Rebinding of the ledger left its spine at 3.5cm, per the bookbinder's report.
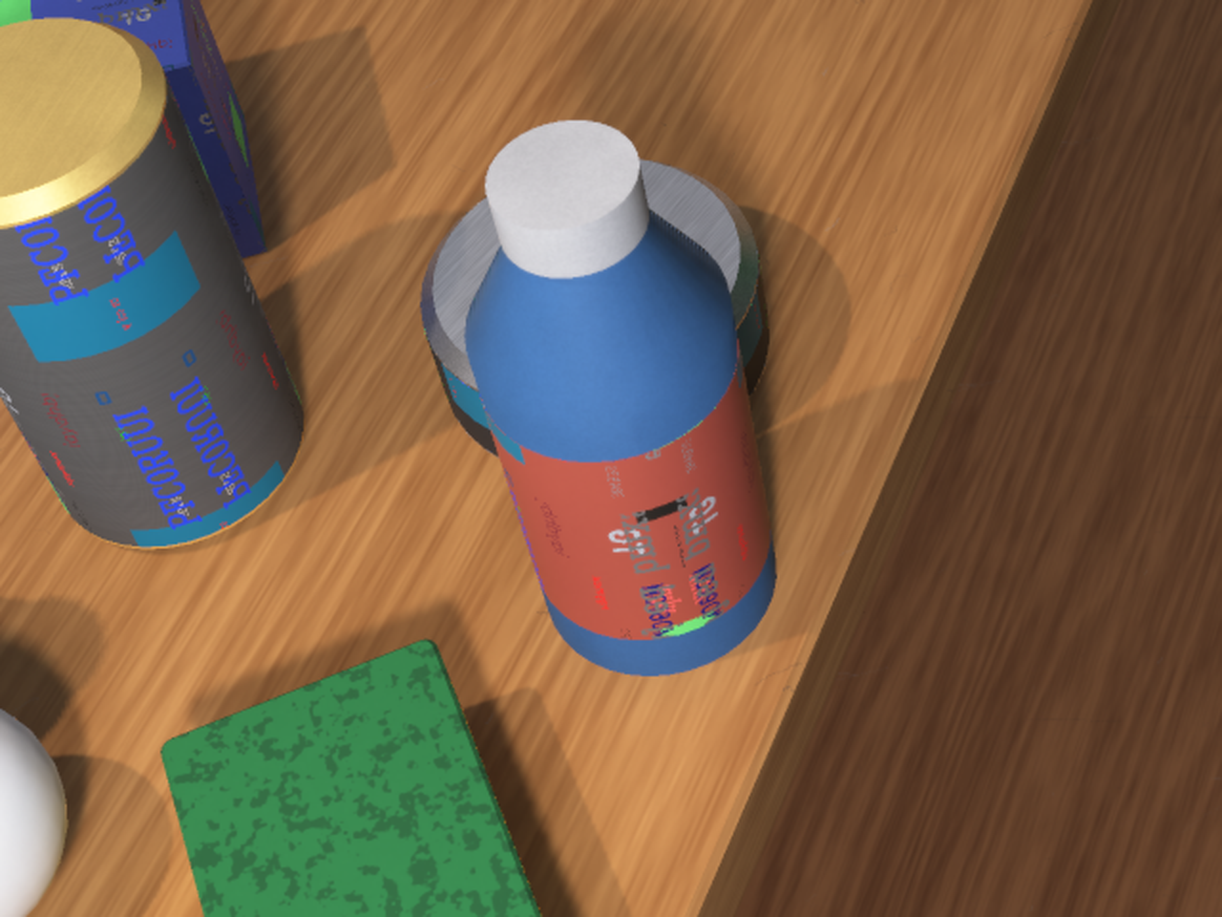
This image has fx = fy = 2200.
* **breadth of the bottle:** 5.4cm.
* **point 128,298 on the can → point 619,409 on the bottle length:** 12.3cm.
